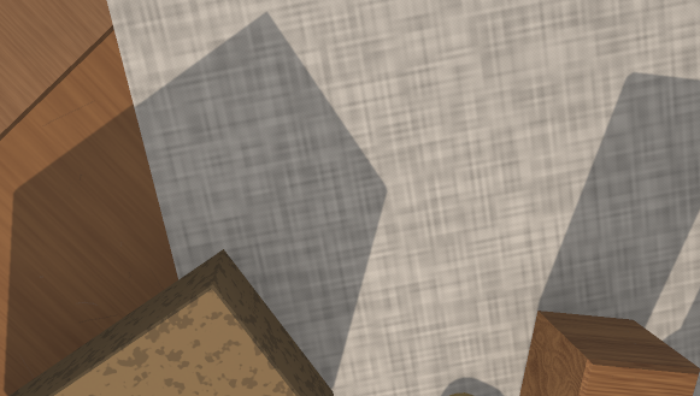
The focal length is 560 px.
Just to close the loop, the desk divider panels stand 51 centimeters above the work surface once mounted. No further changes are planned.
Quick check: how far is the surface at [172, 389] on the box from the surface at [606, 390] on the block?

~14.1 centimeters.

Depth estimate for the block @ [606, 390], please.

~19.3 centimeters.

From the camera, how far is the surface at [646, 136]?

~21.5 centimeters.

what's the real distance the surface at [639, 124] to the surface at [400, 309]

~11.1 centimeters.

